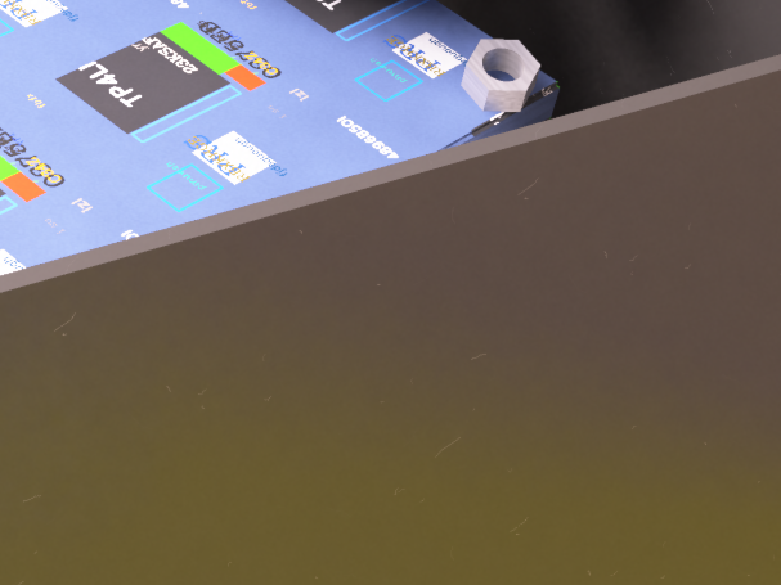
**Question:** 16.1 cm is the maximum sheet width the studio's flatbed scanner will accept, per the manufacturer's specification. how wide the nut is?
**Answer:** approx. 1.7 cm

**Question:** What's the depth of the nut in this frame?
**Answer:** approx. 58.5 cm

